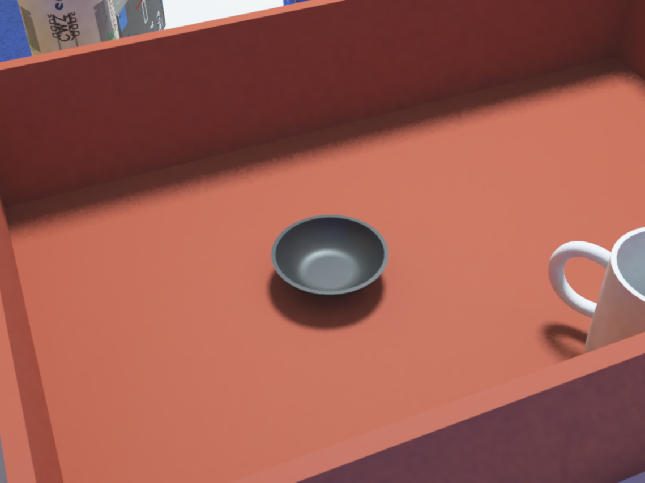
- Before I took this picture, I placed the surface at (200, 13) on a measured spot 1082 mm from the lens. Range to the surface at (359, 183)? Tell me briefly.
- 812 mm from the camera.
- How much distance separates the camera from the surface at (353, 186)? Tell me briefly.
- 809 mm from the camera.
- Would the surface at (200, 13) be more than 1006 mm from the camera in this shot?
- Yes
